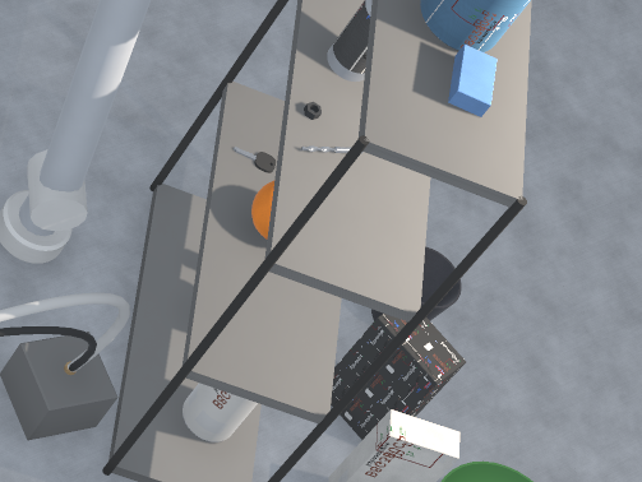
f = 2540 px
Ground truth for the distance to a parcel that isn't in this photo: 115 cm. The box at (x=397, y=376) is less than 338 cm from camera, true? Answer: Yes
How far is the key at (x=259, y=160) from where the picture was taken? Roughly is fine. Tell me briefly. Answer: Approximately 286 cm.
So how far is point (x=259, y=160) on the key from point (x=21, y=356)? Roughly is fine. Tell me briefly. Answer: Just about 35 cm.
